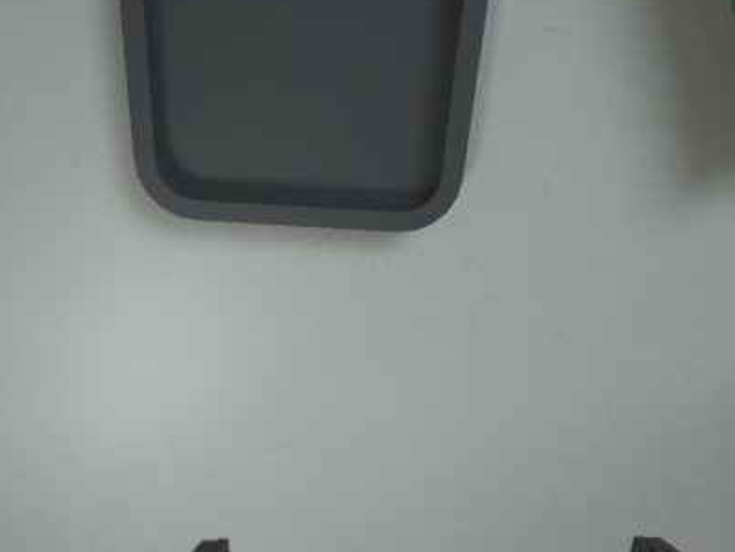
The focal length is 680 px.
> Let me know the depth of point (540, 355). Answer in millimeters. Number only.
299
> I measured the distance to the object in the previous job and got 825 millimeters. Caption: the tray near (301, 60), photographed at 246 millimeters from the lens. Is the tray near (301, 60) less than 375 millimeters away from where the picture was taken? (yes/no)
Yes
